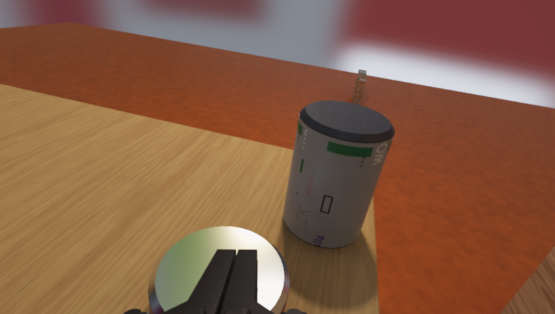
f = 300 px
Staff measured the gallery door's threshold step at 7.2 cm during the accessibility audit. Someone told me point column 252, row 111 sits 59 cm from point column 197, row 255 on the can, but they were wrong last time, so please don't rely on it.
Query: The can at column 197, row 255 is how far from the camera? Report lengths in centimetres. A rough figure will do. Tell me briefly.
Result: About 19 cm.
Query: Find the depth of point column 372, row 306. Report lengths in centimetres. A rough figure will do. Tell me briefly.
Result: Roughly 21 cm.
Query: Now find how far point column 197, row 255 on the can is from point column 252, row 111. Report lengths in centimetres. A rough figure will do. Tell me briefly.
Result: approx 240 cm
